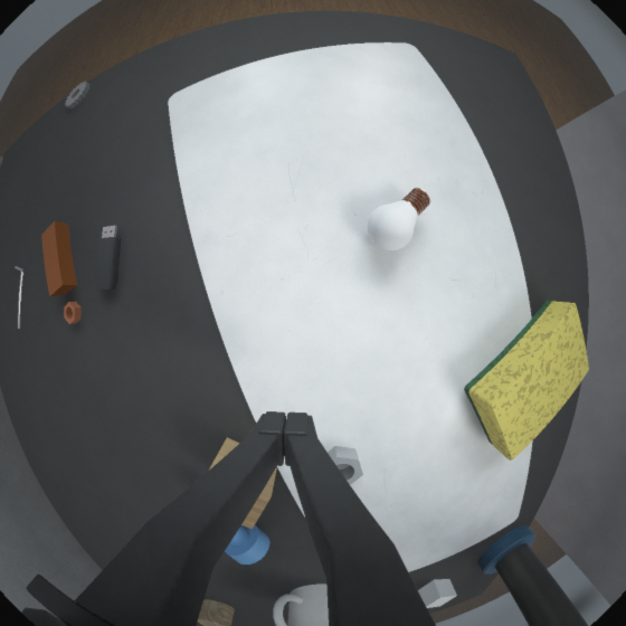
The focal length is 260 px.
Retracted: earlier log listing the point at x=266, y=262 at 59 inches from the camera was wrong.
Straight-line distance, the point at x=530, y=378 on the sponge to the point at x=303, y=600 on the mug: 12.7 inches.
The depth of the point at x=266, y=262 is 5.9 inches.
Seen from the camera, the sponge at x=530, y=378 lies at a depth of 4.9 inches.
